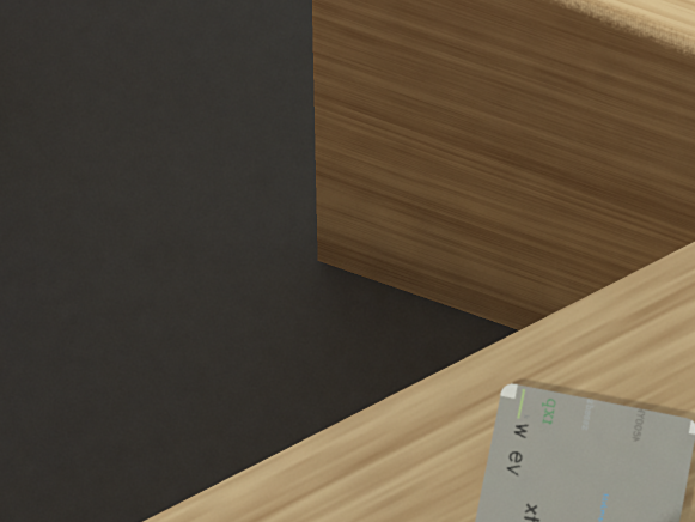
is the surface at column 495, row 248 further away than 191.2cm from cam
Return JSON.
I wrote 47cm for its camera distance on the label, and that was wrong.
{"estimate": false}
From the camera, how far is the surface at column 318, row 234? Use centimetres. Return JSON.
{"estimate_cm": 157.9}
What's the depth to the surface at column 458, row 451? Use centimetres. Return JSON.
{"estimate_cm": 106.5}
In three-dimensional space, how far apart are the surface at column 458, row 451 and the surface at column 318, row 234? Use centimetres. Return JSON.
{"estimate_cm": 52}
